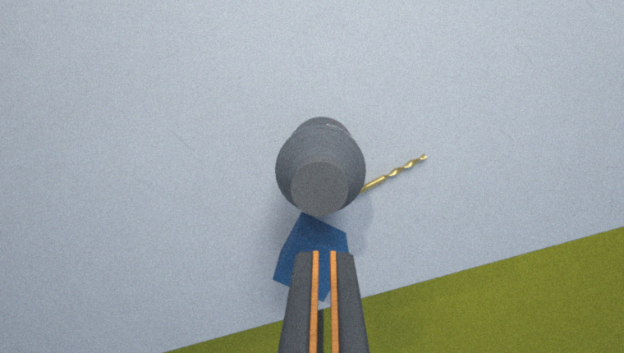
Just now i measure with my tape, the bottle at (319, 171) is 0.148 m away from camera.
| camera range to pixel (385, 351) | 1.29 m |
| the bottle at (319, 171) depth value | 0.148 m |
